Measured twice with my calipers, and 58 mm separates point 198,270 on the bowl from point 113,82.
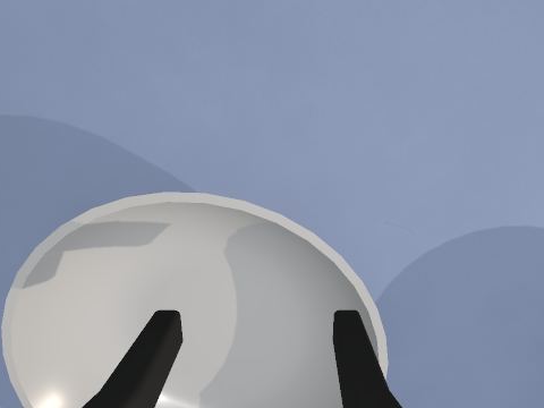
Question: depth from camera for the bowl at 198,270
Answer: 119 mm.

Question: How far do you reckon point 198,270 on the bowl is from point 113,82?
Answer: 58 mm.

